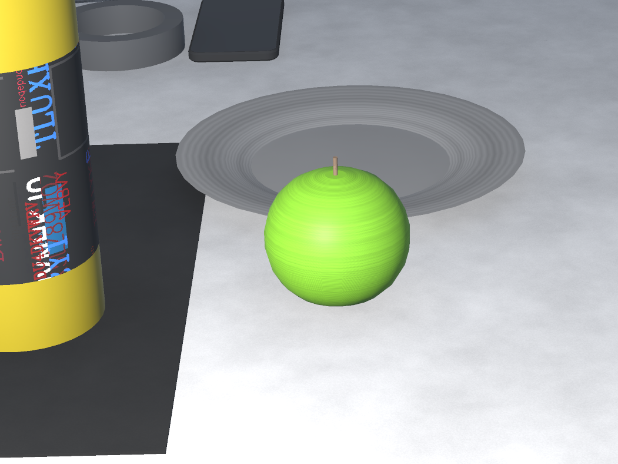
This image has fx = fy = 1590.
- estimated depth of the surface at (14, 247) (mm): 815
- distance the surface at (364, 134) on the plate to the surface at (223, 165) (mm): 111
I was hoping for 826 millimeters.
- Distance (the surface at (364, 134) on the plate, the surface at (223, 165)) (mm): 111
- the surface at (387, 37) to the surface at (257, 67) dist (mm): 119
